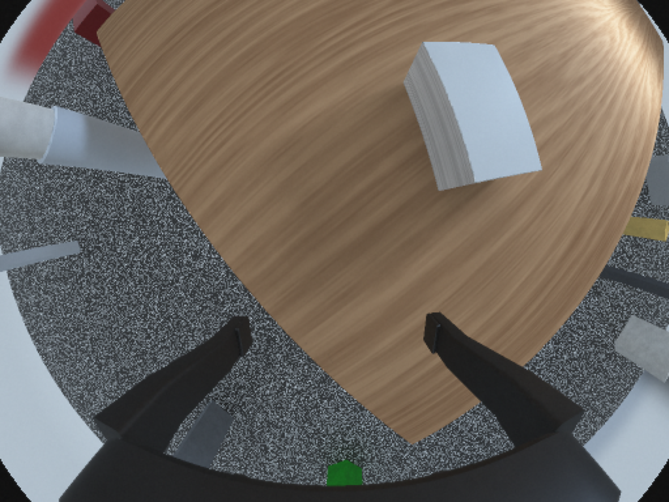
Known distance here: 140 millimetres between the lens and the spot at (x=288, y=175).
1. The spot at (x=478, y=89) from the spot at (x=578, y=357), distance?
Approx. 1850 millimetres
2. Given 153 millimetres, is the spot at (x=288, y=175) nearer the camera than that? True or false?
True
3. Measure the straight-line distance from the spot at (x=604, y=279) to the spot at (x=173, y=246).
Approx. 2298 millimetres
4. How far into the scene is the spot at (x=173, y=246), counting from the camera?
Approx. 864 millimetres
